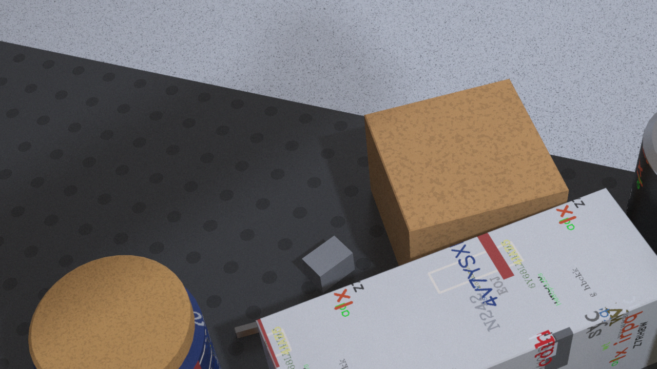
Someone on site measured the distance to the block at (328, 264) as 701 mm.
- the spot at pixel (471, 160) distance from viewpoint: 665 mm
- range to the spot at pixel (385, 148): 678 mm
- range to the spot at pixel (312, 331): 591 mm
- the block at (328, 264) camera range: 701 mm
